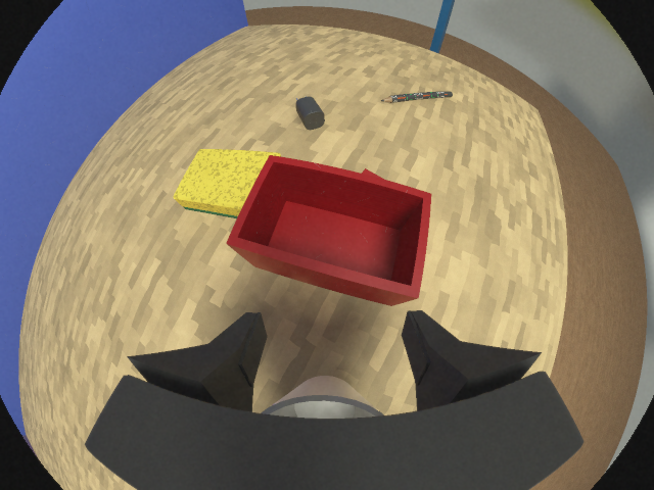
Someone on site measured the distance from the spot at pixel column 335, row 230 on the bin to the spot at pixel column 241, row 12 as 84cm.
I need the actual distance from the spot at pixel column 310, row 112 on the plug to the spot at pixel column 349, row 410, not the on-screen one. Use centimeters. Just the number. 30
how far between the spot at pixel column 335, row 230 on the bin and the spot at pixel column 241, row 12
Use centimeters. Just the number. 84
